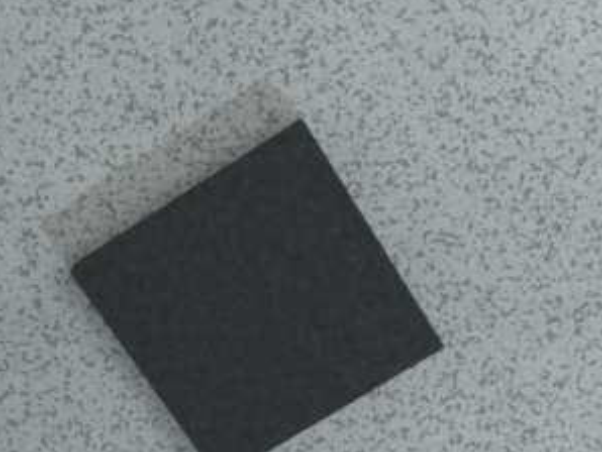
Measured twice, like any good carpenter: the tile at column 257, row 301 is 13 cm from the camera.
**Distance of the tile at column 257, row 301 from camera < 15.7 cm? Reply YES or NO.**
YES

